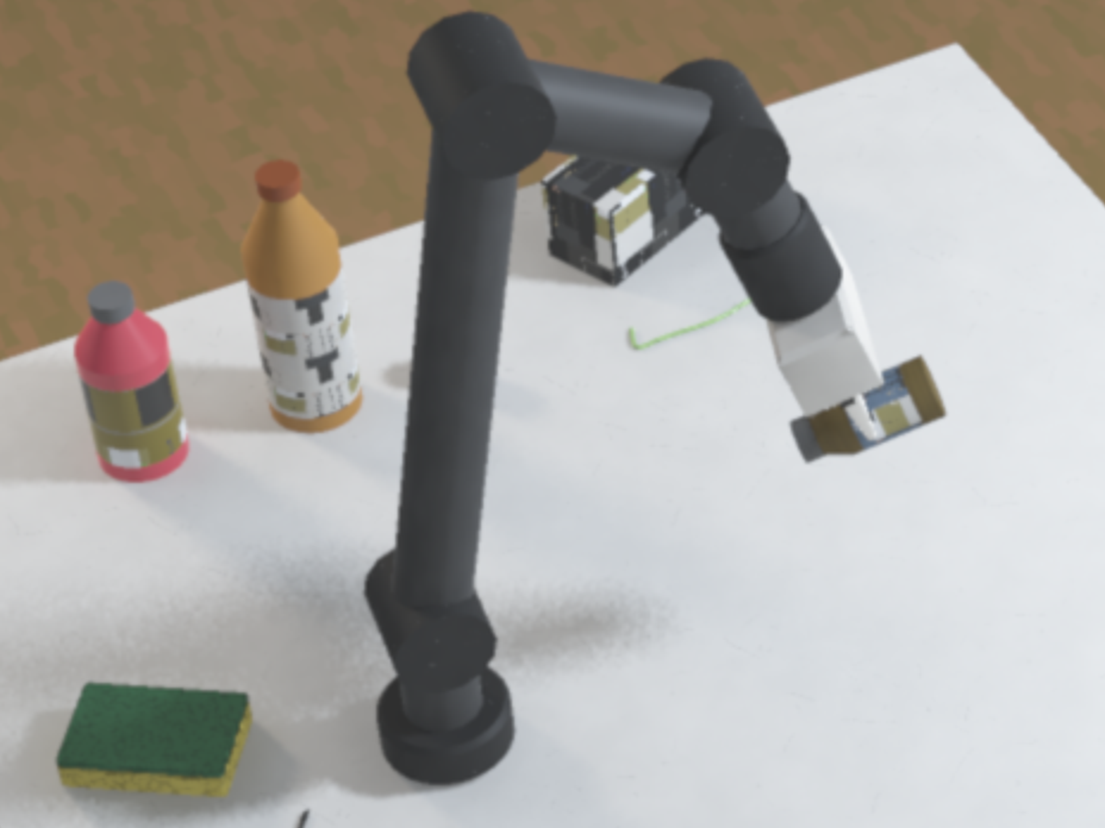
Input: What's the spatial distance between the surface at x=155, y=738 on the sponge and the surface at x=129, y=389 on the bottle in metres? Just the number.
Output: 0.28
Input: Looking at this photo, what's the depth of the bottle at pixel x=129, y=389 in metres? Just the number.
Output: 2.47
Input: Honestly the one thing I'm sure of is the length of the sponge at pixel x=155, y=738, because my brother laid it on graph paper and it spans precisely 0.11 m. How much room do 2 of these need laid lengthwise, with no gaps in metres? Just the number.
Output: 0.22
